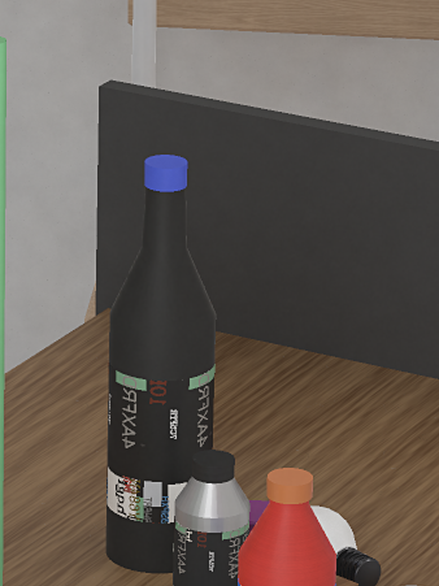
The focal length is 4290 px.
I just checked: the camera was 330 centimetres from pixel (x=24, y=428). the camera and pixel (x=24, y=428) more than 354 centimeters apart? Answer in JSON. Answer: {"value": false}
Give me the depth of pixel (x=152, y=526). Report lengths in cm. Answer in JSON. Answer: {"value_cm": 304}
